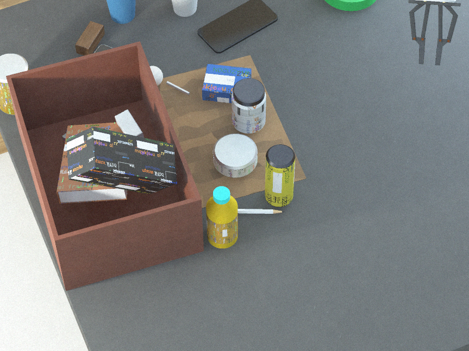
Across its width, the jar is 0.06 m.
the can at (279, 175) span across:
0.05 m.
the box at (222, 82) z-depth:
2.37 m.
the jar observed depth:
2.27 m.
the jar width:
0.06 m.
